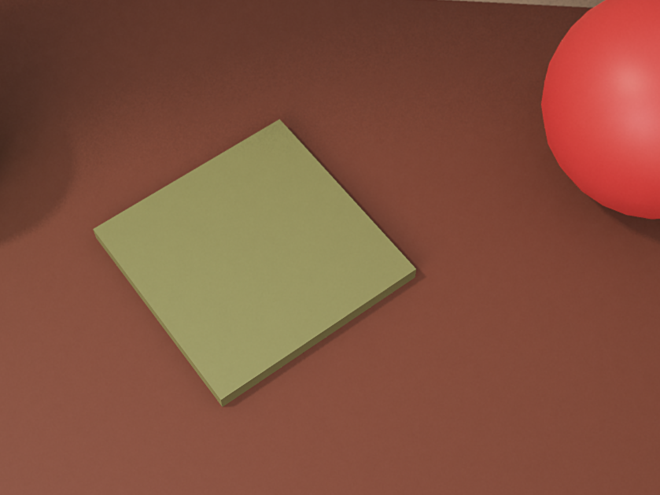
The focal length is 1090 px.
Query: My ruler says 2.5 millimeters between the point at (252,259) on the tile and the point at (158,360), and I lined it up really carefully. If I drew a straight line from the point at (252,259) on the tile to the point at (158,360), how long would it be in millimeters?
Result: That 2.5 millimeters doesn't fit this picture. I'd estimate 46 millimeters.
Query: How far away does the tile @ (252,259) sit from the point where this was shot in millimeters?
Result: 360 millimeters
